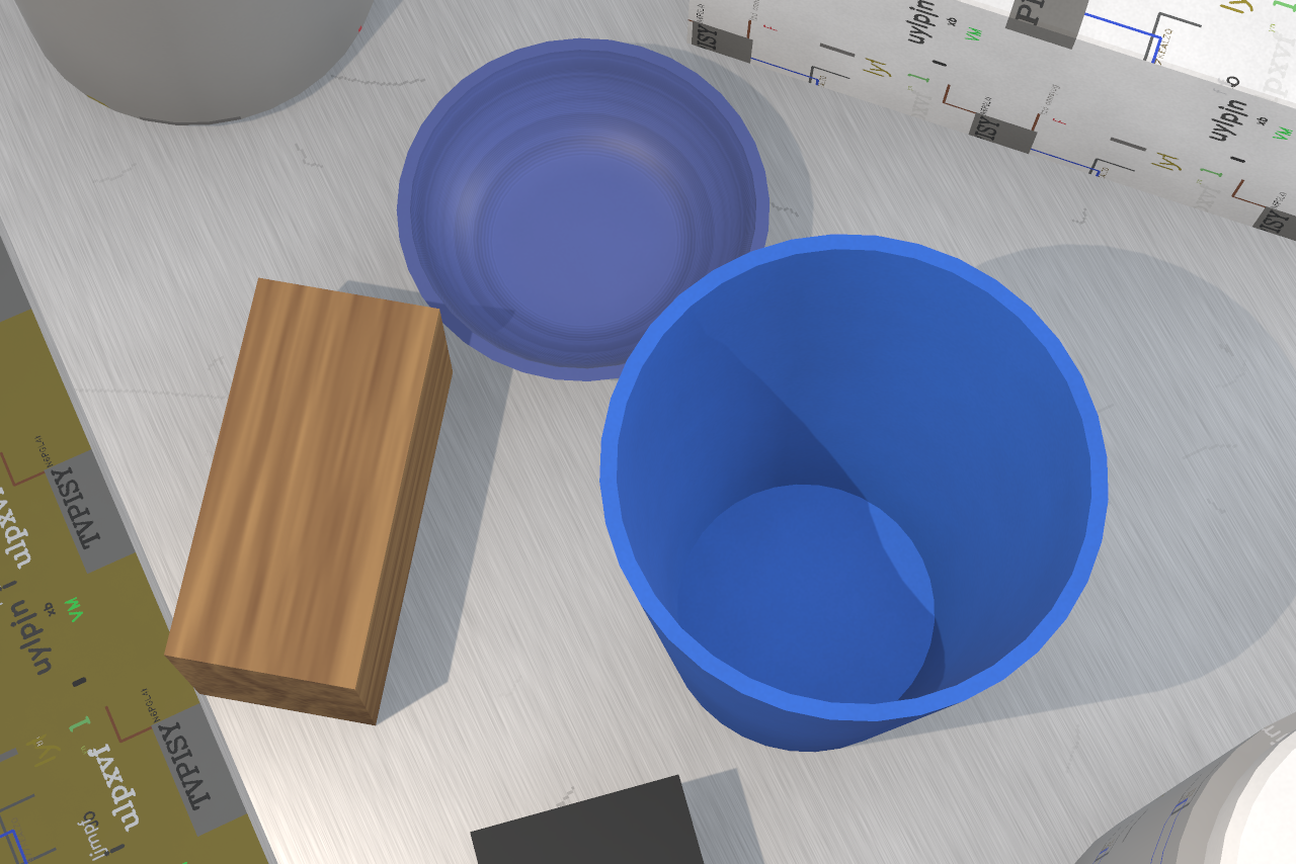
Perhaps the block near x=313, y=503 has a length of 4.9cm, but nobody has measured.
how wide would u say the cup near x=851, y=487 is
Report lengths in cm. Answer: approximately 9cm
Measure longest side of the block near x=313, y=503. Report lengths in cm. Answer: approximately 9cm
